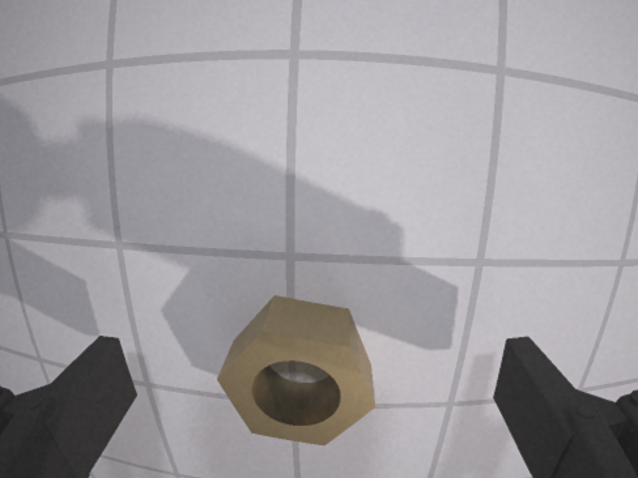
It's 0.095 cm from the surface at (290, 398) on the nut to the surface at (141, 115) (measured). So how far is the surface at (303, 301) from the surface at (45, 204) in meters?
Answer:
0.093 m.
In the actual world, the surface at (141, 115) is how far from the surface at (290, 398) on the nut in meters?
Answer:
I think there's been a mix-up: it looks like 0.095 m, not 0.095 cm.
